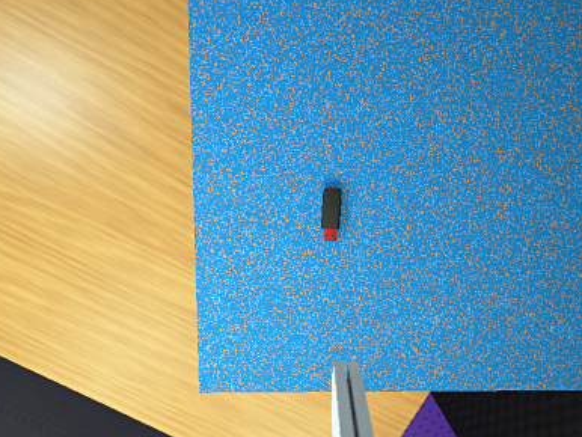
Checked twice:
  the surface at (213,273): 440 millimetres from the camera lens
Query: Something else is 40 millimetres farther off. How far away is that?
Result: 480 millimetres
